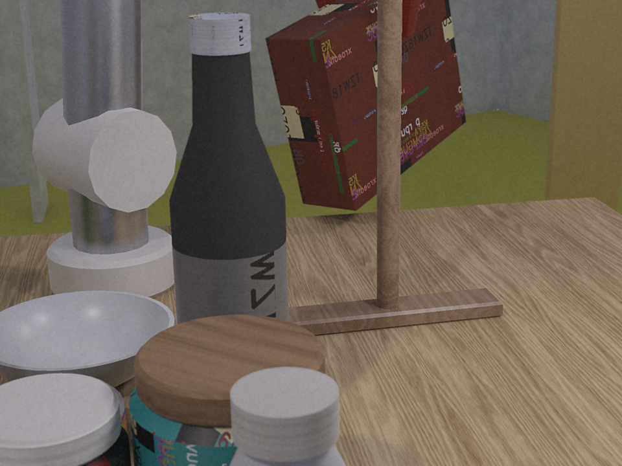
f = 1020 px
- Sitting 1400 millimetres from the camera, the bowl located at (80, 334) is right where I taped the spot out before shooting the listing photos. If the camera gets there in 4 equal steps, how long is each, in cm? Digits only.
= 35
